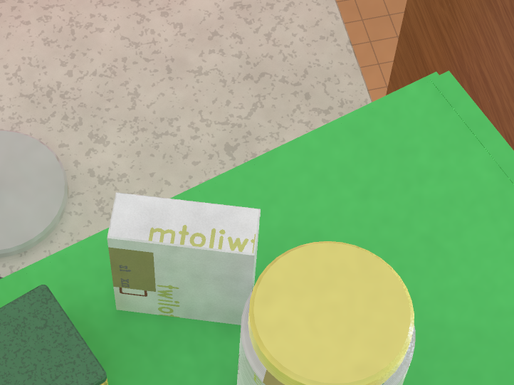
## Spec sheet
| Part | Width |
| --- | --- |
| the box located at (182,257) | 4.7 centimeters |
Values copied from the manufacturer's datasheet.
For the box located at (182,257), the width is 4.7 centimeters.
